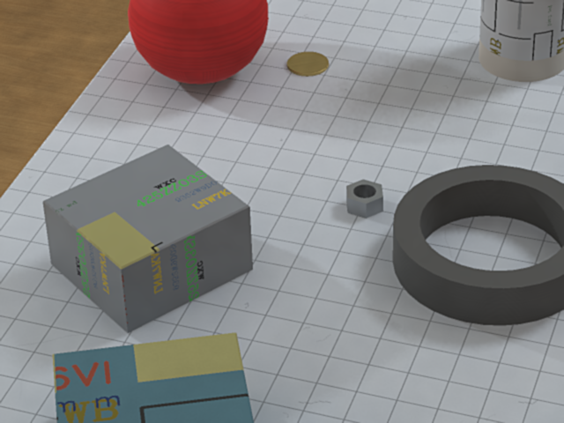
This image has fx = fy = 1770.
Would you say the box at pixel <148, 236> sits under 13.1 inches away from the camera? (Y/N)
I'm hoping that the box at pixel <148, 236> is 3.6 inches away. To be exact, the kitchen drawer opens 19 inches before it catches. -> N.
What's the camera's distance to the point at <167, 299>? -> Along the camera's viewing axis, the point at <167, 299> is 34.8 inches out.
